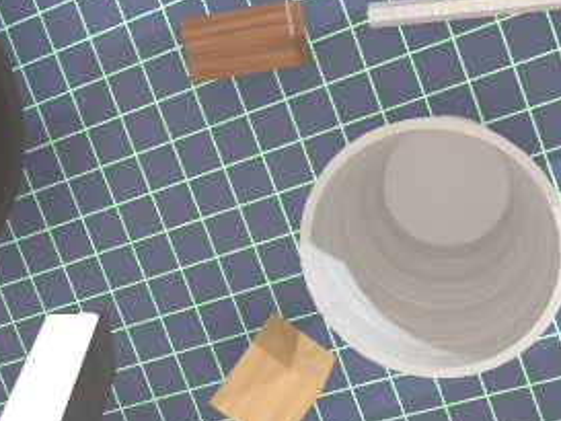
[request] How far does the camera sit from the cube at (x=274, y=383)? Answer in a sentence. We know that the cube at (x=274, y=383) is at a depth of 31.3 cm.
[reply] That's given as 31.3 cm.
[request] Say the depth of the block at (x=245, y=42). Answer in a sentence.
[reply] It's 29.2 cm away.
